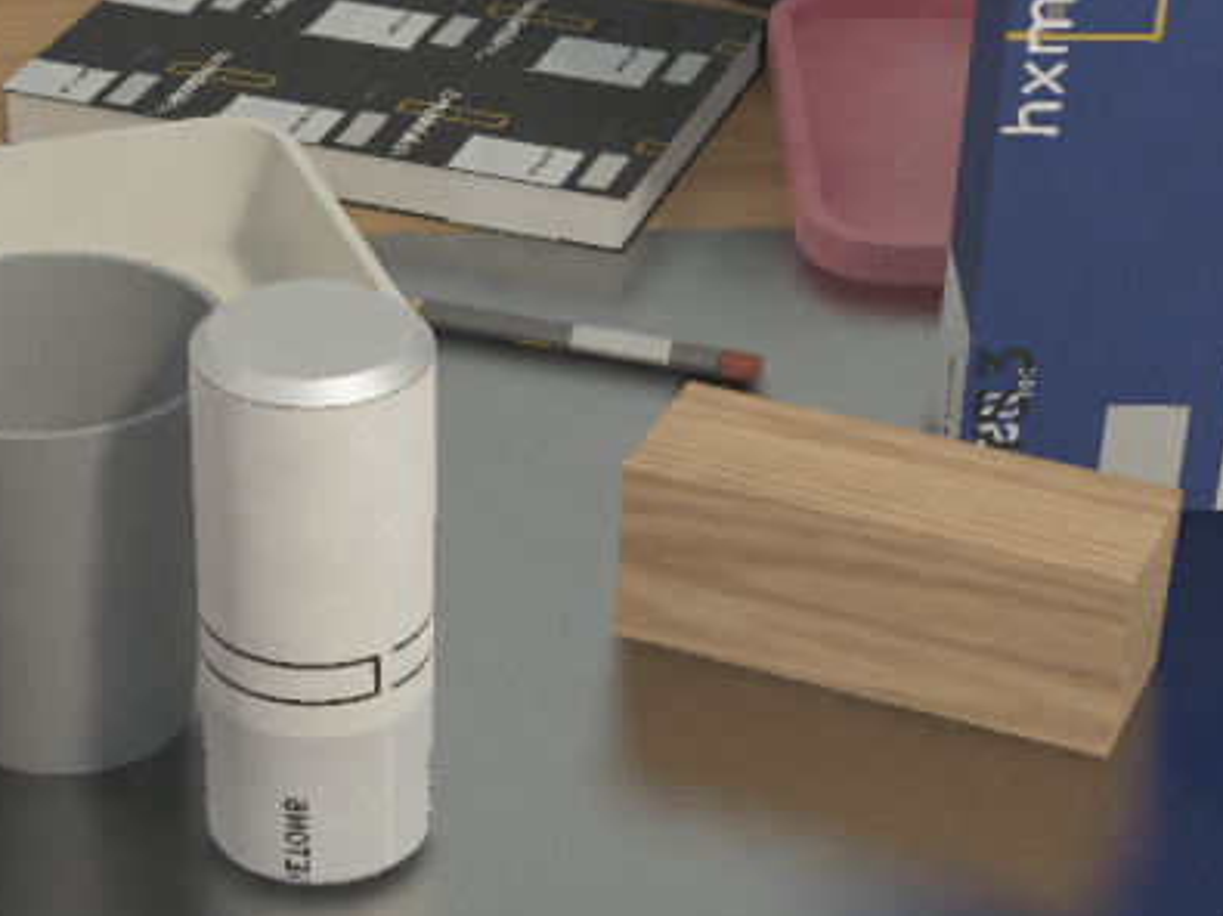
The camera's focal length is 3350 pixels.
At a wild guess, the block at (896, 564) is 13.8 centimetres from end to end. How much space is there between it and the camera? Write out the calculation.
Actual size ~ 13.4 cm
Edges: (620, 507), (1158, 626)
Size in pixels = sqrt((1158 - 620)**2 + (626 - 507)**2) = 551 px
Depth = focal length * actual size / size in pixels = 3350 * 13.4 / 551 = 81.5 cm
